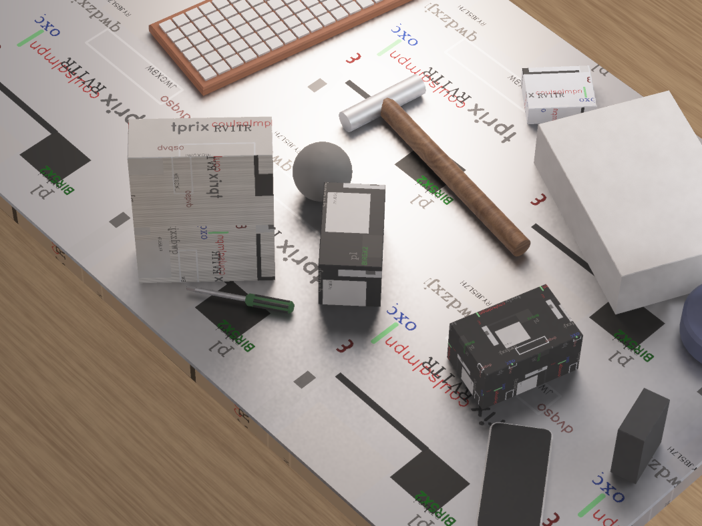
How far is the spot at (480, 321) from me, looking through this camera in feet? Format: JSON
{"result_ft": 8.2}
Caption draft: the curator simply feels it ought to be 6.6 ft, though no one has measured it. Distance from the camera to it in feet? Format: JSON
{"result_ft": 8.2}
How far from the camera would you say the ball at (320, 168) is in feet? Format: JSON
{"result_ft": 8.6}
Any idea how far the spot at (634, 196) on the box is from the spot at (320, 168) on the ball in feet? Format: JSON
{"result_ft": 1.2}
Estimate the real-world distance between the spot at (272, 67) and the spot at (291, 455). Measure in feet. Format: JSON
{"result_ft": 1.9}
